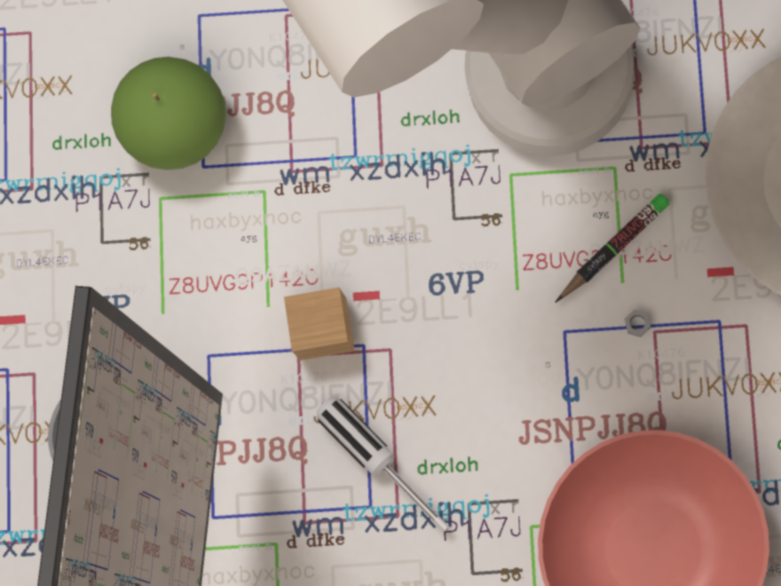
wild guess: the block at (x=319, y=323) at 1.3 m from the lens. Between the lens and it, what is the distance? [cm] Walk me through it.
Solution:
Actual span: about 4.1 cm
Edge pixels: (288, 329), (349, 318)
Span in the image = sqrt((349 - 288)^2 + (329 - 318)^2) = 62 px
Focal length: about 2280 px
Distance = focal length * actual span / span in the image = 2280 * 4.1 / 62 = 150.8 cm
